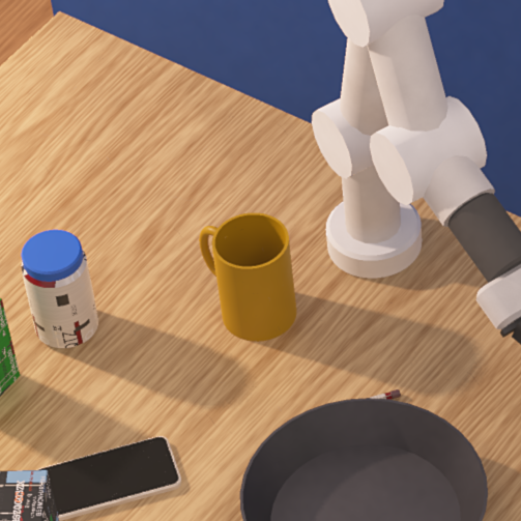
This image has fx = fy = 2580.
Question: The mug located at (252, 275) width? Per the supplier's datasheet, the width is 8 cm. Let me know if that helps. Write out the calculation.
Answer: Actual span = 8.0 cm (your figure)
No estimate is needed, so the answer is 8.0 cm.
